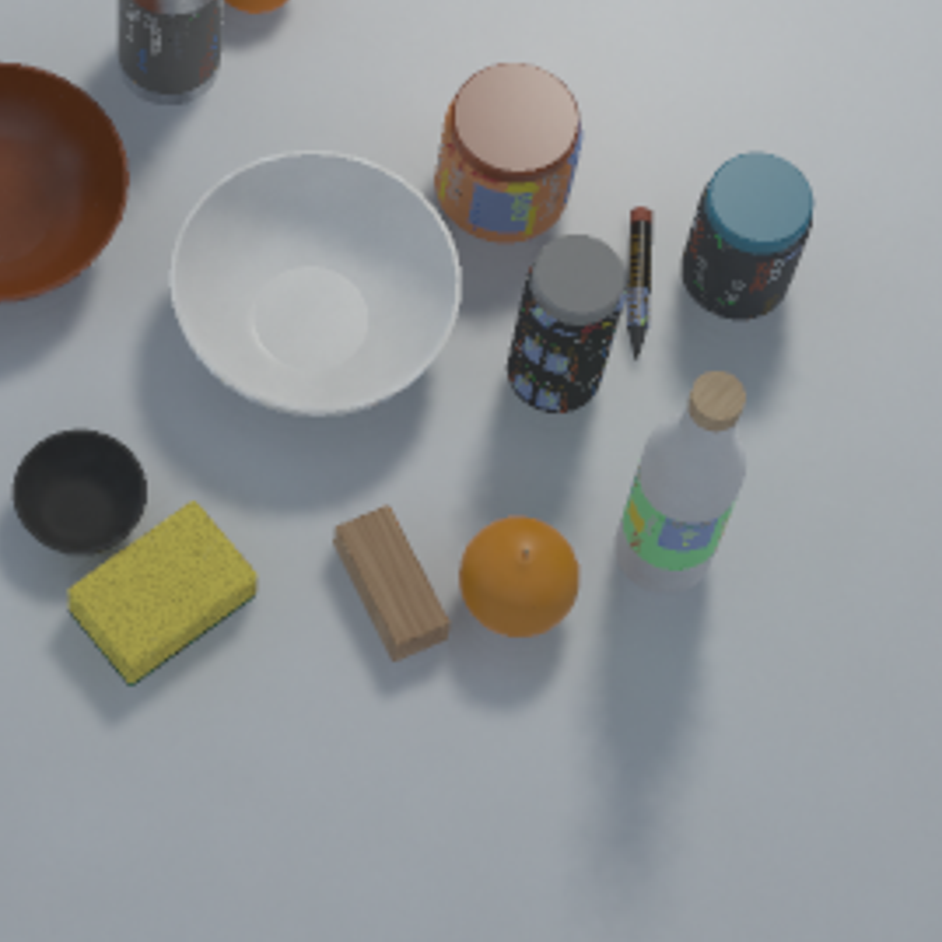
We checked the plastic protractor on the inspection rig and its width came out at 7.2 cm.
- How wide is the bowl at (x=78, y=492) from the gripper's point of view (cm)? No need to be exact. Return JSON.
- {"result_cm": 8}
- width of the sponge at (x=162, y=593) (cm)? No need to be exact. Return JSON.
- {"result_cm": 7}
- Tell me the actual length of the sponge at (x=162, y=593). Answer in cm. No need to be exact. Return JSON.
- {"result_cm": 10}
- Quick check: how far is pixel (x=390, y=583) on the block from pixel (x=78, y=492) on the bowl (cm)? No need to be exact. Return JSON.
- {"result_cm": 20}
